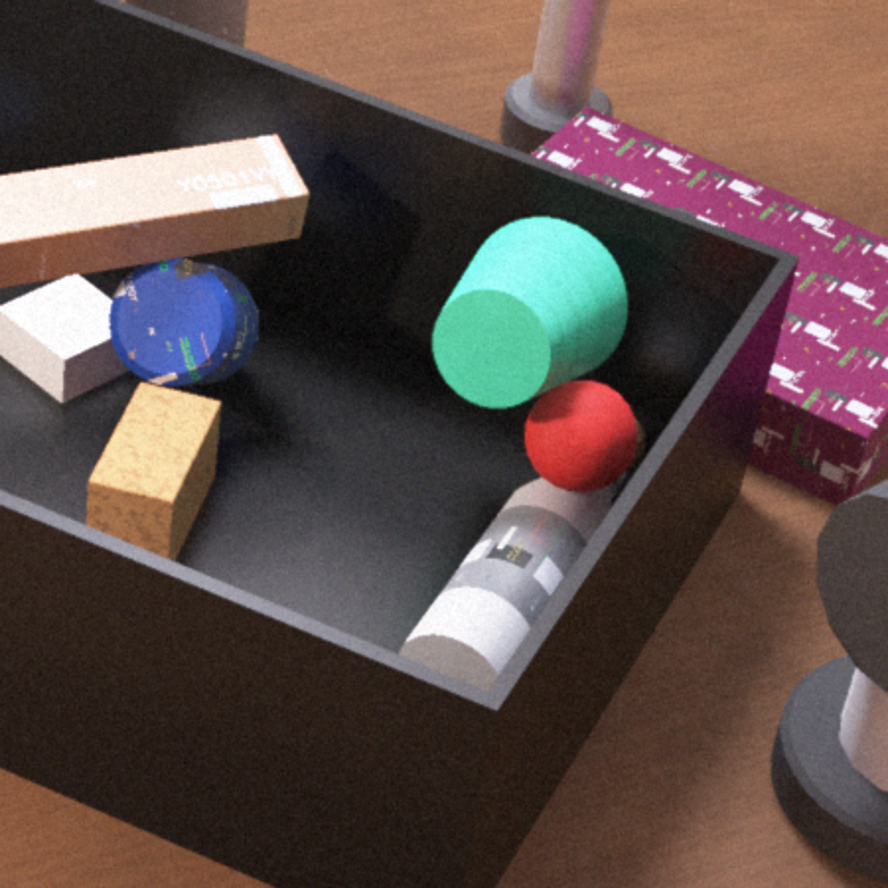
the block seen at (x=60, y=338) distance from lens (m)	1.6
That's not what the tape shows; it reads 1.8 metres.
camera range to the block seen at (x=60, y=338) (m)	1.8
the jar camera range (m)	1.7
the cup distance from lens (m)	1.6
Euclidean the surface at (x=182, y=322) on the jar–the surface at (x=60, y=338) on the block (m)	0.1
